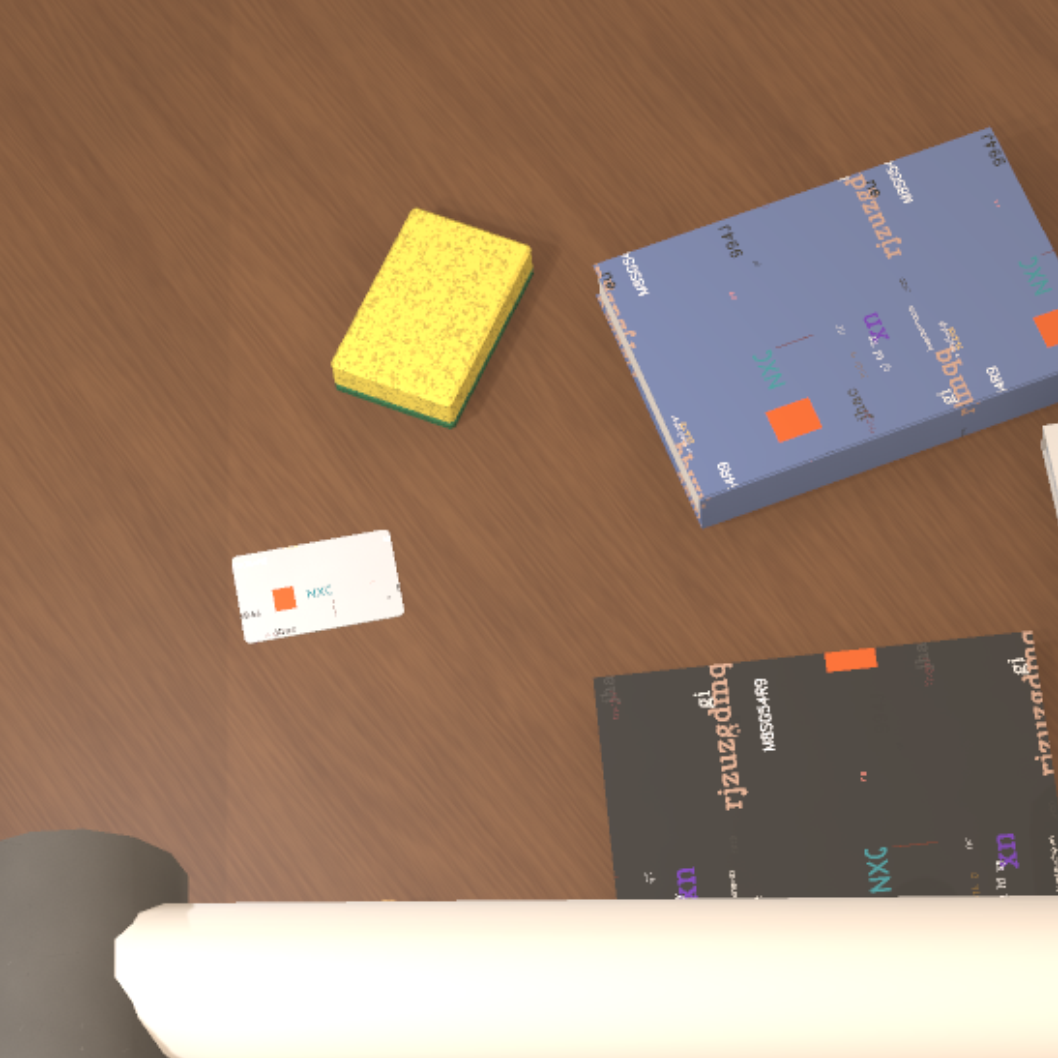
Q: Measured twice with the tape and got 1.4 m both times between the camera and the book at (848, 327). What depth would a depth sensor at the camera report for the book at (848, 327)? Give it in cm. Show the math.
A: Distance ≈ 140.0 cm (your figure)
So the depth is 140.0 cm.
